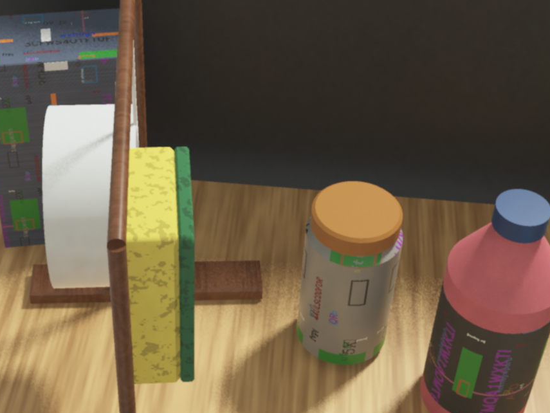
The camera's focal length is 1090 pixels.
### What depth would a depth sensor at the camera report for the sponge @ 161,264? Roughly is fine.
About 42 centimetres from the camera.

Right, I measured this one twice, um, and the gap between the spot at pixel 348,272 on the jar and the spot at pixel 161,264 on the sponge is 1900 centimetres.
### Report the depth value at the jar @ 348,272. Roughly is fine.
Approximately 66 centimetres.

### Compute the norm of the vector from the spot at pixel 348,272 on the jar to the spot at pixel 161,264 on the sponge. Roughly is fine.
Roughly 25 centimetres. The 1900 centimetres figure must have the wrong number or unit.

